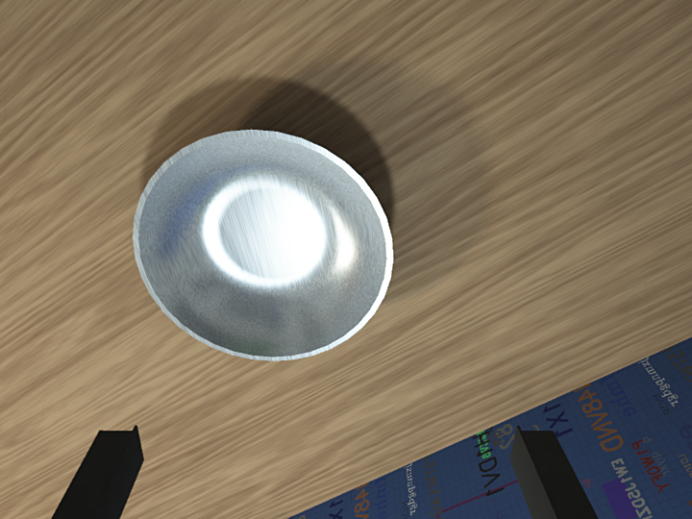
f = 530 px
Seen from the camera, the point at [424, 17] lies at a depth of 25.5 centimeters.
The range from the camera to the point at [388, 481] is 81.2 centimeters.
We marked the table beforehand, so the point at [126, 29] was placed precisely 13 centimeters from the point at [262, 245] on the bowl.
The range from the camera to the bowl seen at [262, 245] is 31 centimeters.
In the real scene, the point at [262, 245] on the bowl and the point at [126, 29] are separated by 13 centimeters, point to point.
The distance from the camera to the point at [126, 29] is 26 centimeters.
